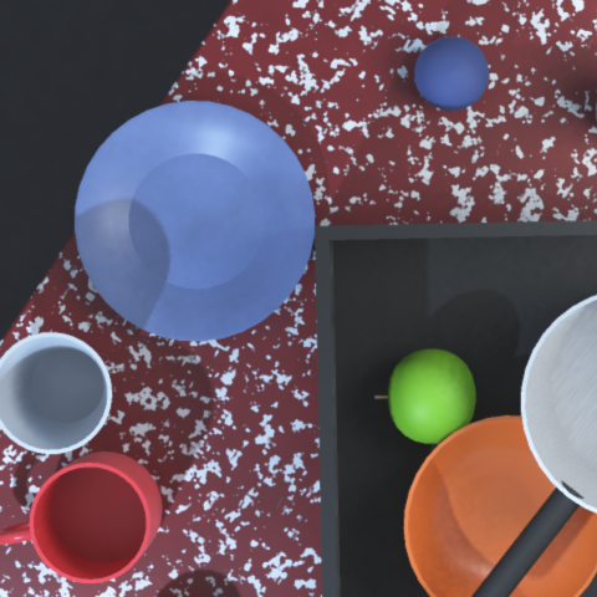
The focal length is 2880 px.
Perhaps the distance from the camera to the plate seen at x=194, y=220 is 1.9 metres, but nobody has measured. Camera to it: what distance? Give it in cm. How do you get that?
Physical size ≈ 18.3 cm
Opposite edges: (75, 221), (314, 221)
Size in pixels = 314 - 75 = 239 px
Distance = focal length * physical size / size in pixels = 2880 * 18.3 / 239 = 220.5 cm
